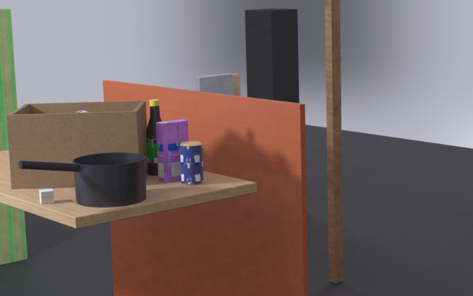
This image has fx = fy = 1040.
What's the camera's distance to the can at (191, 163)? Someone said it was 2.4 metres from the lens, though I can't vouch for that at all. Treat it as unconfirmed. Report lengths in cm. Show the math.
True span ~ 12.9 cm
Opposite edges: (190, 141), (192, 185)
Apparent span = sqrt((192 - 190)**2 + (185 - 141)**2) = 44 px
Depth = focal length * true span / apparent span = 1040 * 12.9 / 44 = 304.9 cm
